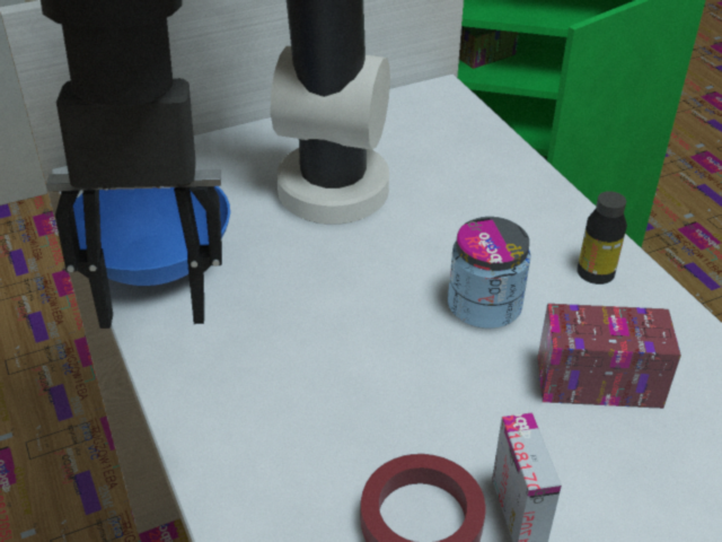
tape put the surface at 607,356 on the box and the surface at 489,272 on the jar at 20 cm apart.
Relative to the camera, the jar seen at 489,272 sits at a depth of 130 cm.
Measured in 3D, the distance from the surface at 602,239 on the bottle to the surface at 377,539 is 58 cm.
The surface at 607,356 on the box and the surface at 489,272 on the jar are 20 cm apart.
